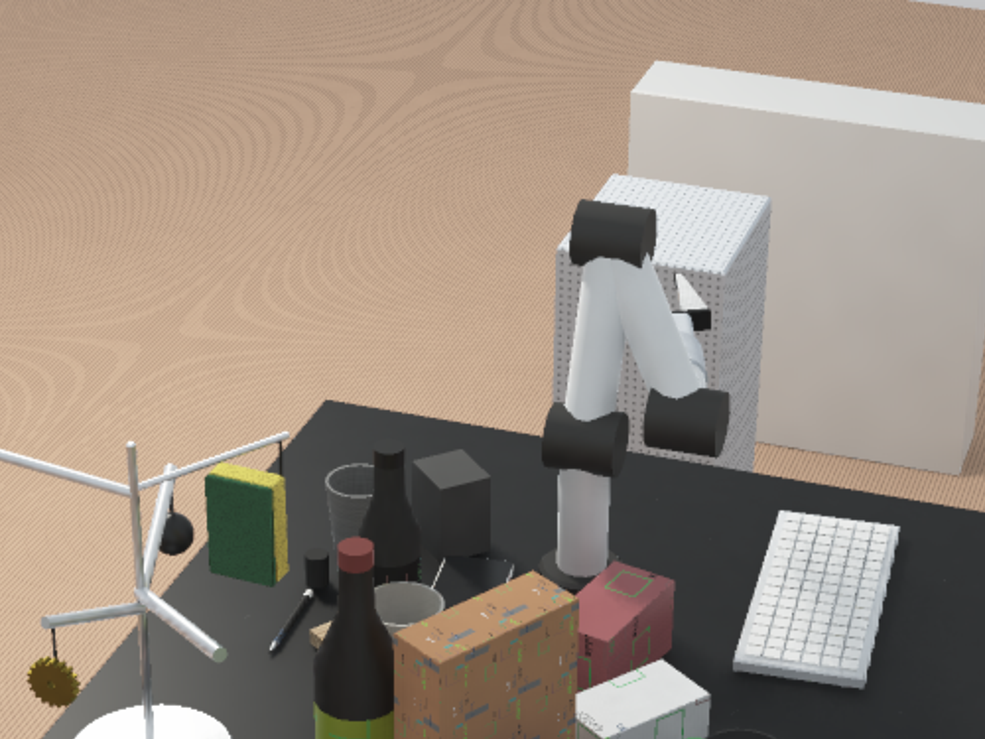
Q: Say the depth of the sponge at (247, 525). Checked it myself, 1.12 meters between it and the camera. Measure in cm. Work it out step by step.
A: Distance from the camera ~ 112.0 cm (given)
There's nothing to calculate: the depth is 112.0 cm.
